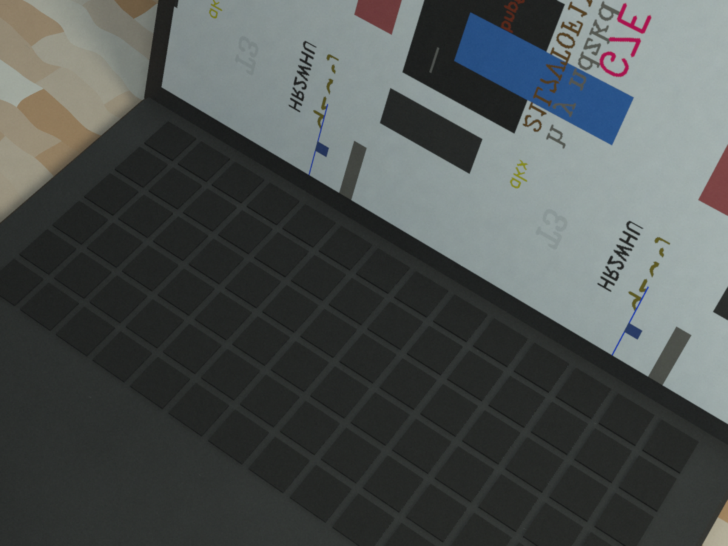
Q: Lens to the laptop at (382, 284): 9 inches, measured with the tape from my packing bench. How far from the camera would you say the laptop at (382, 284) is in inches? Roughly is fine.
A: 9 inches.
